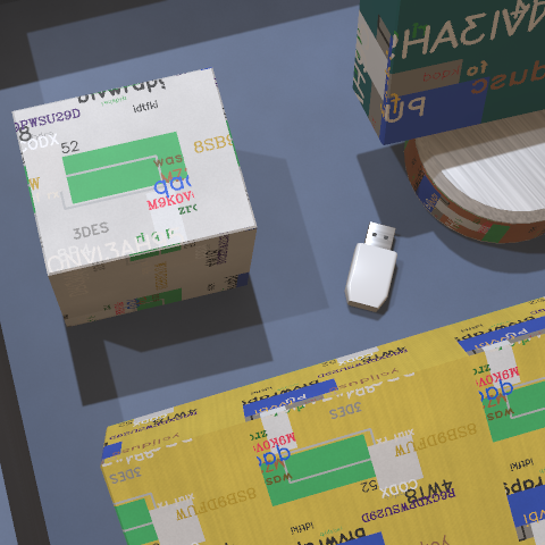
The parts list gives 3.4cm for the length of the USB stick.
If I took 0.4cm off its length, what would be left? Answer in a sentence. That would be 3cm.
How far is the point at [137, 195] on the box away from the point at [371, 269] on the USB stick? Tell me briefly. 10.3cm
